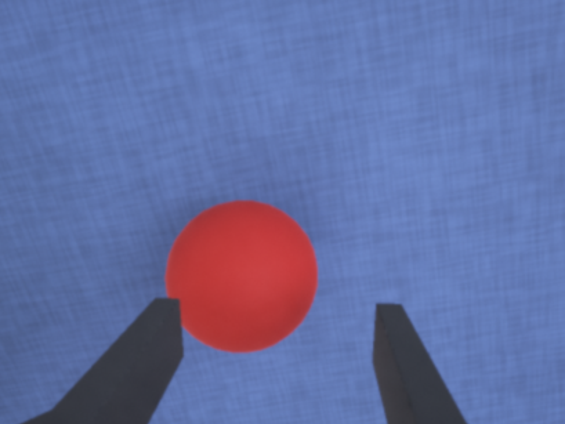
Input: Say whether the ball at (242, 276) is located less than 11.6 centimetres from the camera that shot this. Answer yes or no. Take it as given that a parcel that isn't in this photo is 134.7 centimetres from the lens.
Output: No
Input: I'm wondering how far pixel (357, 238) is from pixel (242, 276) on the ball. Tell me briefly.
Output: Approximately 8.2 centimetres.
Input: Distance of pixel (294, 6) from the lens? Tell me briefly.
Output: Around 17.2 centimetres.
